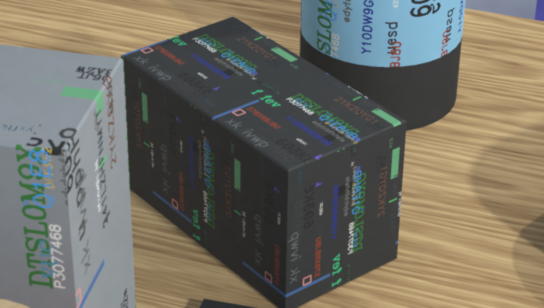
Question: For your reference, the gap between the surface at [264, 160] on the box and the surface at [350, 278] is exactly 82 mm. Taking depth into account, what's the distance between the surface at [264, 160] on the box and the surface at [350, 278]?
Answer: 82 mm.

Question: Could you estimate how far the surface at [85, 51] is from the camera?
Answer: 842 mm.

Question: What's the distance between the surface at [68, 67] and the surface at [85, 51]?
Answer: 361 mm.

